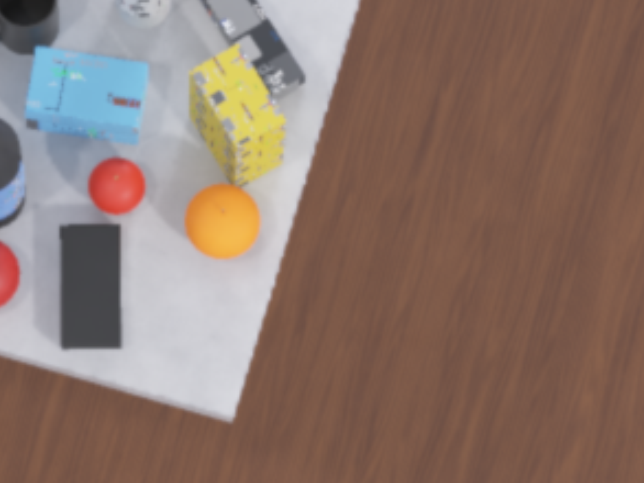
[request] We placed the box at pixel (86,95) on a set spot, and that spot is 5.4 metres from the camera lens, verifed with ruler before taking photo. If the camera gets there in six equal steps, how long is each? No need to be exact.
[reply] 0.9 metres
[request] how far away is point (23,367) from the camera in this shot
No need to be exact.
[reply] 6.3 metres
